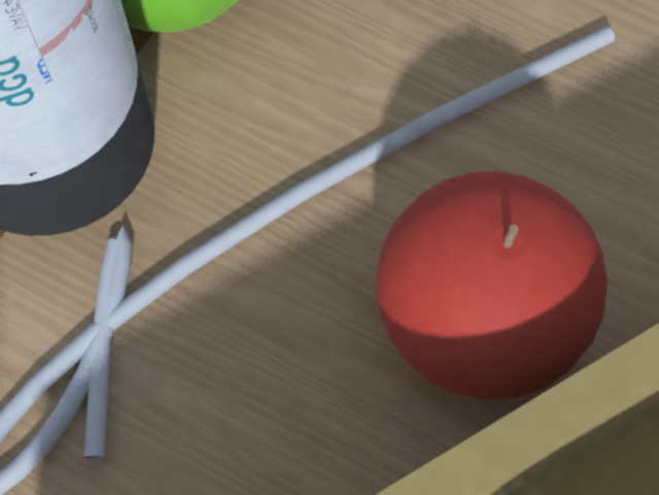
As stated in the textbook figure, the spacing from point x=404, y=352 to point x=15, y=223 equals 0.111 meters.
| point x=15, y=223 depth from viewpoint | 0.28 meters |
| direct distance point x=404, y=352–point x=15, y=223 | 0.111 meters |
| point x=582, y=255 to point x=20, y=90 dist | 0.129 meters |
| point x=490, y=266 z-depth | 0.23 meters |
